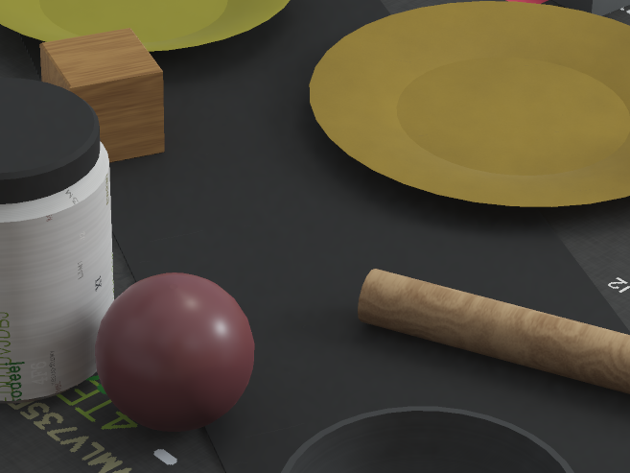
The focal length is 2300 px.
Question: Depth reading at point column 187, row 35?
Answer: ~49.7 inches

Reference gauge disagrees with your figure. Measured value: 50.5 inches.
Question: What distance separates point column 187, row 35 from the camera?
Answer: 50.5 inches

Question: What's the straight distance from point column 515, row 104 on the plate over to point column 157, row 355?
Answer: ~13.7 inches

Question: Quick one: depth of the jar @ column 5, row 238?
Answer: ~37.6 inches

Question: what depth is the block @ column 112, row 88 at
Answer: ~45.3 inches

